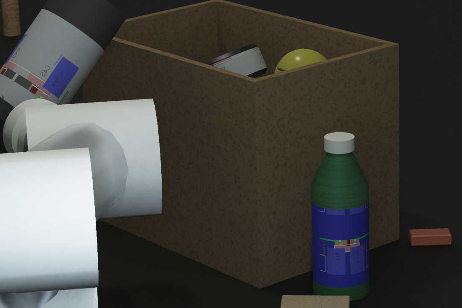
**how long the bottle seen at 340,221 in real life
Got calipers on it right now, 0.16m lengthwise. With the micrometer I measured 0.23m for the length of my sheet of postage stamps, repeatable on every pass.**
0.16m

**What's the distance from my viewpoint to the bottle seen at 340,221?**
1.71m

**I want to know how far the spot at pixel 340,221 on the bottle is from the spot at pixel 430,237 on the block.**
0.19m

